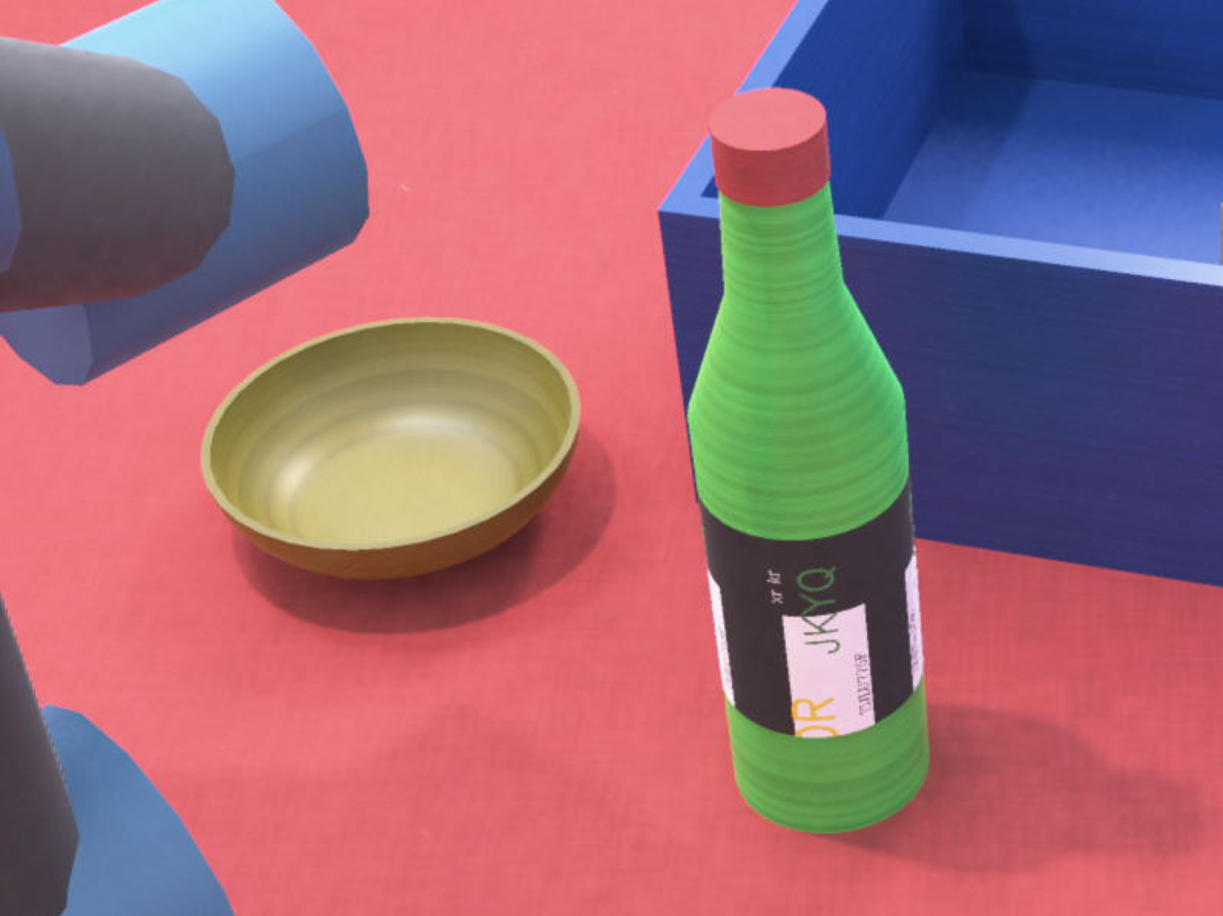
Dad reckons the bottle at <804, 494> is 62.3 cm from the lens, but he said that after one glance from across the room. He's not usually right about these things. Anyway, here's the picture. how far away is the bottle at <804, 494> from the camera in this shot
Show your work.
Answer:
Physical size ≈ 5.9 cm
Endpoints: (695, 473), (906, 447)
Size in the image = sqrt((906 - 695)^2 + (473 - 447)^2) = 213 px
Focal length ≈ 2850 px
Depth = focal length * physical size / size in the image = 2850 * 5.9 / 213 = 78.9 cm
